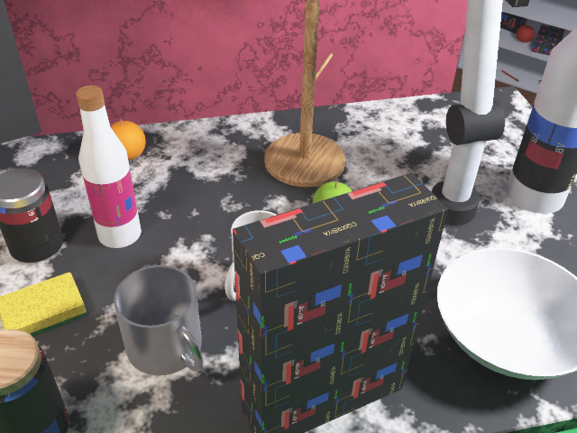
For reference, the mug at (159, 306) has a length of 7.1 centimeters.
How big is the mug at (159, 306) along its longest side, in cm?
7.1 centimeters.
